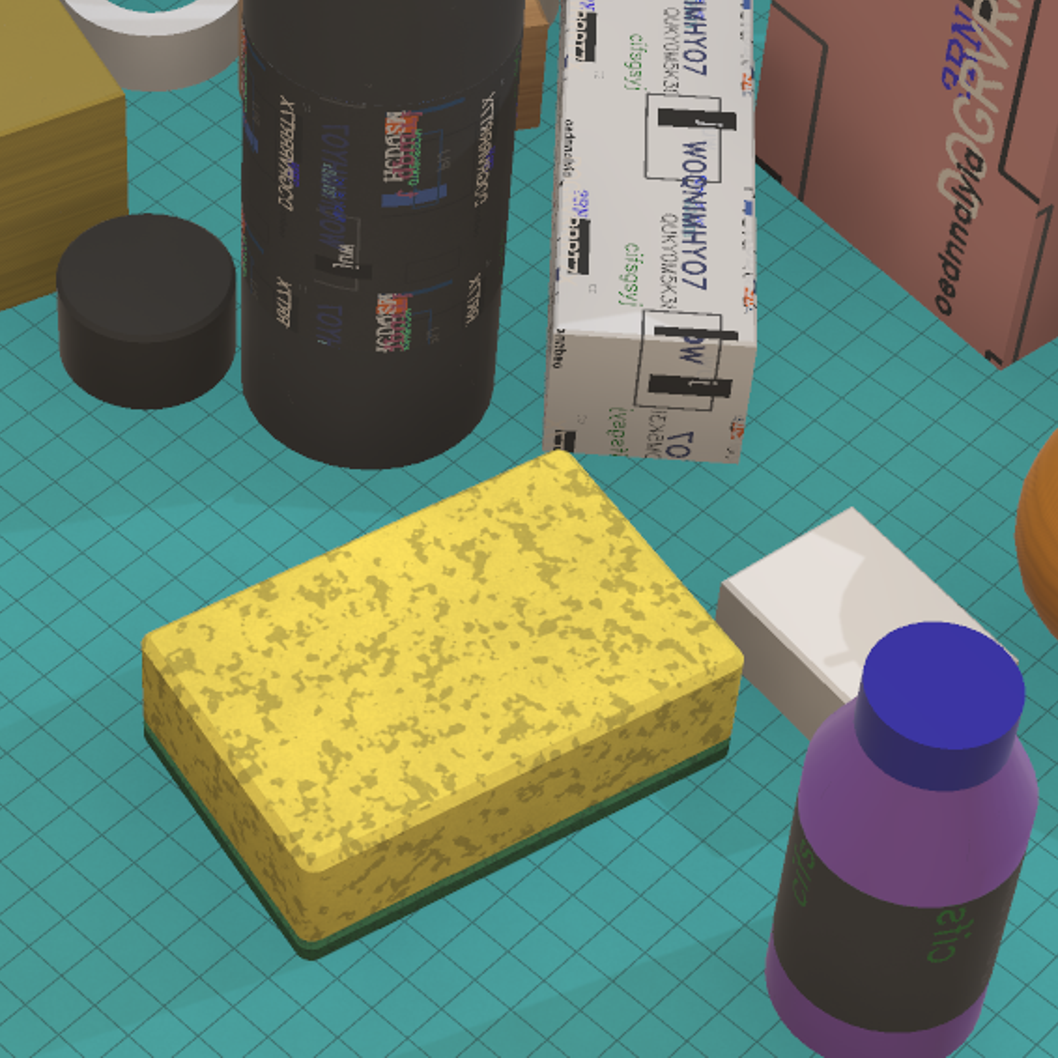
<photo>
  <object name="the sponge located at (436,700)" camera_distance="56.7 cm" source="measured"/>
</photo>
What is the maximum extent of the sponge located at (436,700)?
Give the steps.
Distance ≈ 56.7 cm (given)
Edges: (199, 813), (676, 577)
Apparent size = √((676 - 199)² + (813 - 577)²) = 532 px
Focal length ≈ 3650 px
Actual size = distance · apparent size / focal length = 56.7 · 532 / 3650 = 8.3 cm
